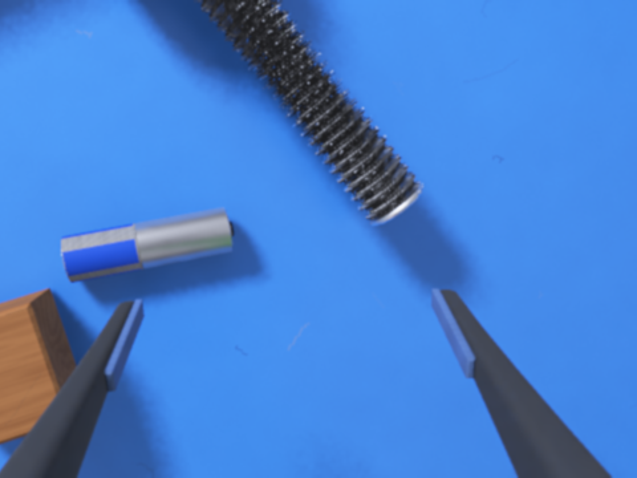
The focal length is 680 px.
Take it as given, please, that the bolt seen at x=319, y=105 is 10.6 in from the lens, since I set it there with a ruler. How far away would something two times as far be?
21.2 in

